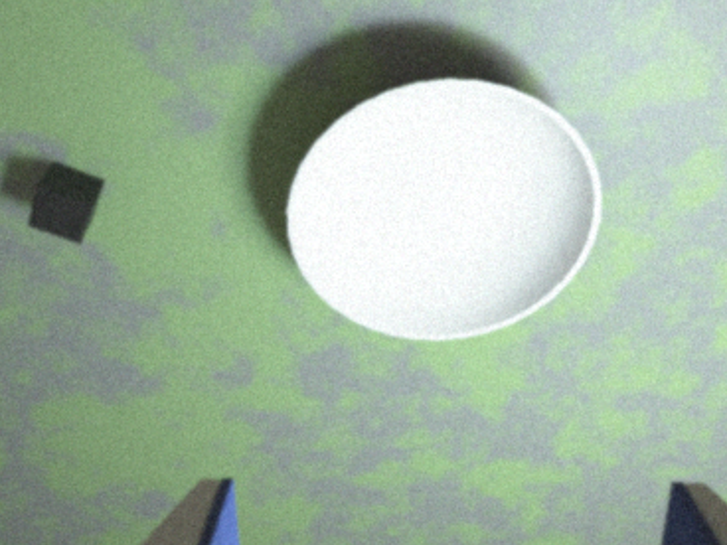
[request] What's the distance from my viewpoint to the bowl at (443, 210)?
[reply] The bowl at (443, 210) sits about 0.47 metres away.
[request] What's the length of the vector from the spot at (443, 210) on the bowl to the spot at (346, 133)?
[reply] 0.09 metres
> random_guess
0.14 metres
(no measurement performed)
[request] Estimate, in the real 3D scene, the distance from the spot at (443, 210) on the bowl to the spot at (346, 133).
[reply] Just about 0.09 metres.
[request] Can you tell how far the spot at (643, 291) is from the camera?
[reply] About 0.52 metres.
